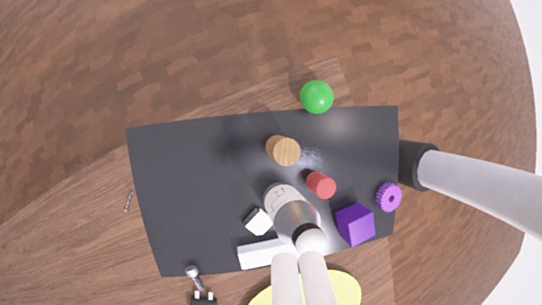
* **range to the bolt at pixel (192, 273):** 284mm
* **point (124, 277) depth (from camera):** 283mm
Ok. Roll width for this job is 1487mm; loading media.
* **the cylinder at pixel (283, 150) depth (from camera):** 249mm
